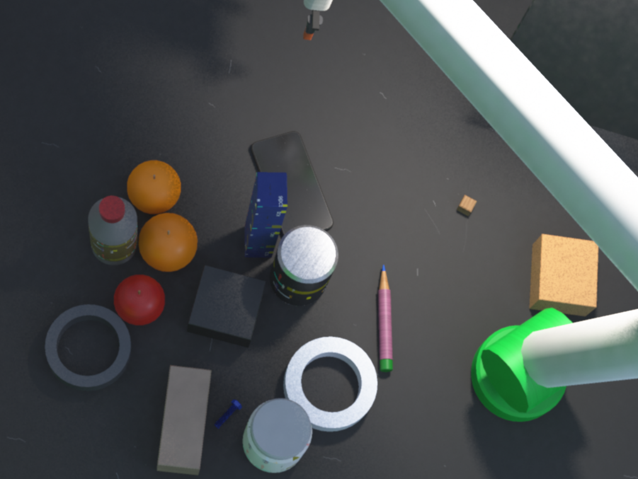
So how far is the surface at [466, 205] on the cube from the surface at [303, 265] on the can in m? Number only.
0.27
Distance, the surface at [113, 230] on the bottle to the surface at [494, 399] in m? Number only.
0.51
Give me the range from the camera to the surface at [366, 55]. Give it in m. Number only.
1.79
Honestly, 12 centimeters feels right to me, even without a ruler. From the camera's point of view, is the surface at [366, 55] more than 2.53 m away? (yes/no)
no
